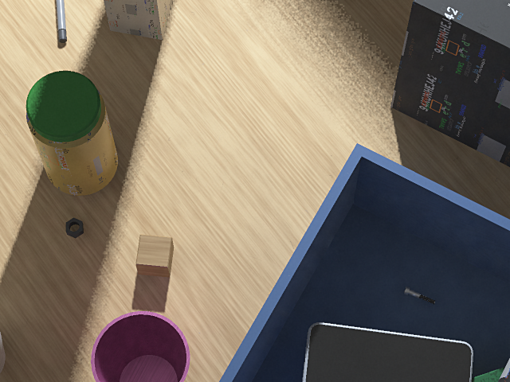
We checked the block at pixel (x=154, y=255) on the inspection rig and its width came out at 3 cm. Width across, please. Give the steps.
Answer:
Real size = 3.0 cm (as stated)
So the width is 3.0 cm.
